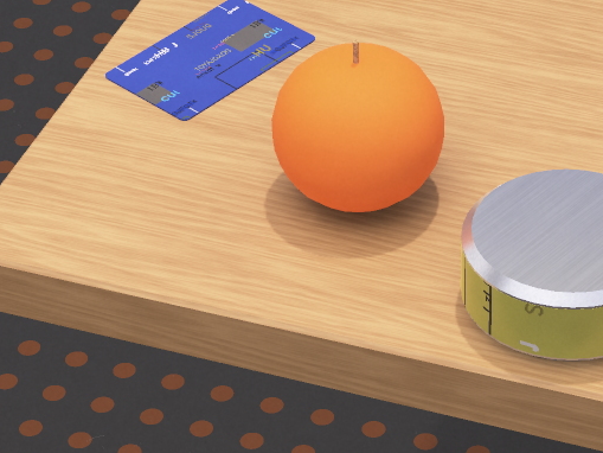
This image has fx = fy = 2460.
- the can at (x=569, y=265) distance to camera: 94.9 cm
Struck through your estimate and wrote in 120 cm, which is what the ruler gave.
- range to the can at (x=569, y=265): 120 cm
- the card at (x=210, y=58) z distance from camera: 142.3 cm
